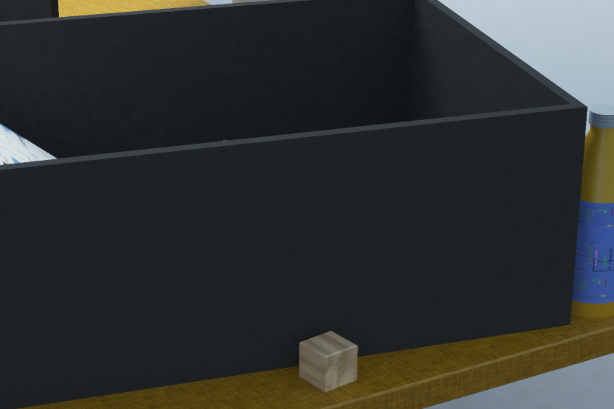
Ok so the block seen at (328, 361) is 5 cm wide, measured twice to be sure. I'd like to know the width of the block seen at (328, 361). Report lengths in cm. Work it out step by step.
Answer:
Physical span = 5.0 cm, as given
So the width is 5.0 cm.
